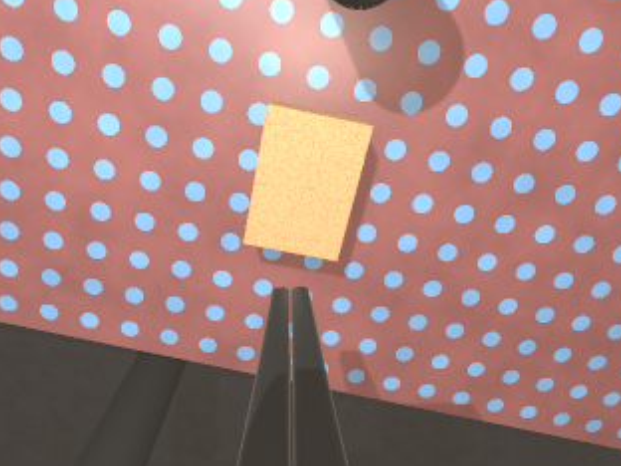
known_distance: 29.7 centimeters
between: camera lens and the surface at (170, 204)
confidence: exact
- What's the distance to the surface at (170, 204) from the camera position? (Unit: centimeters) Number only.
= 29.7
